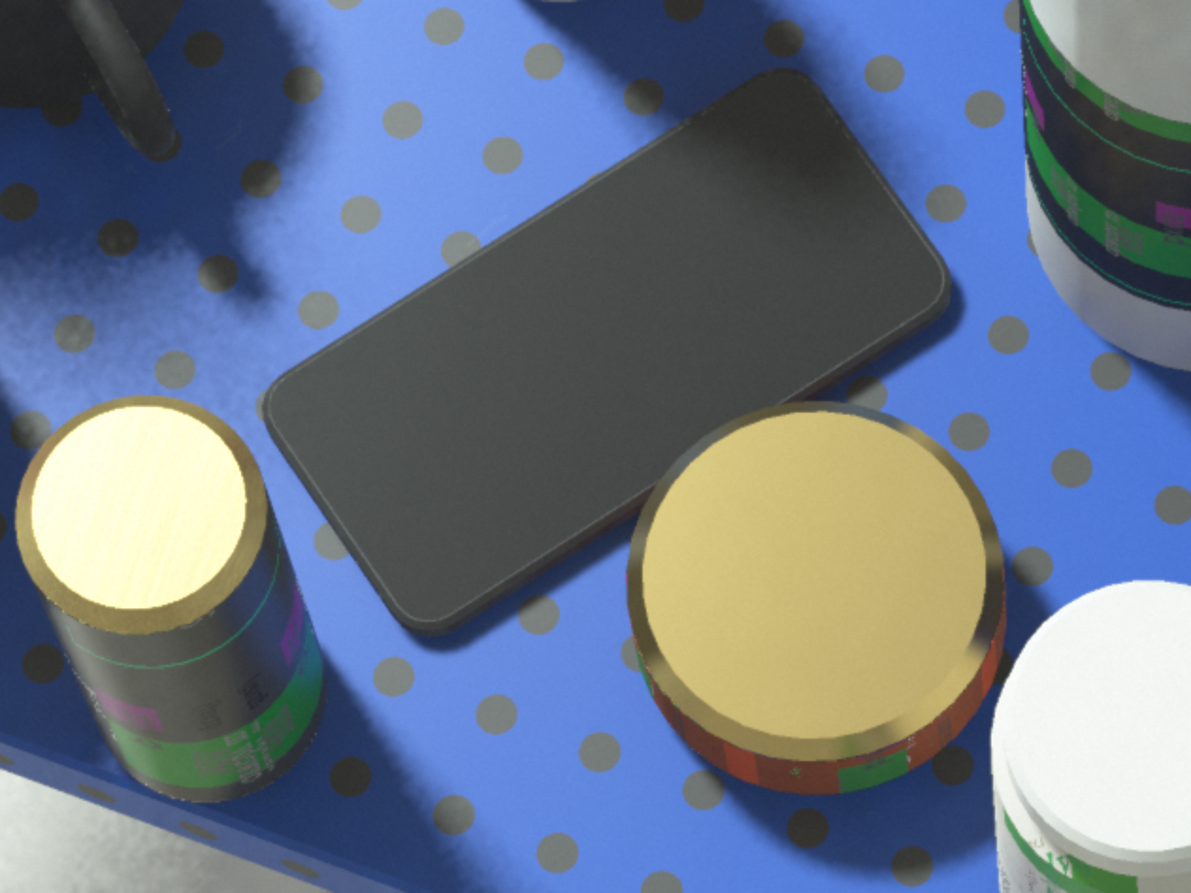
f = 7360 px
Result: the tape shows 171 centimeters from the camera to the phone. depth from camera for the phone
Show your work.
Depth ≈ 171.0 cm (as stated)
So the depth is 171.0 cm.
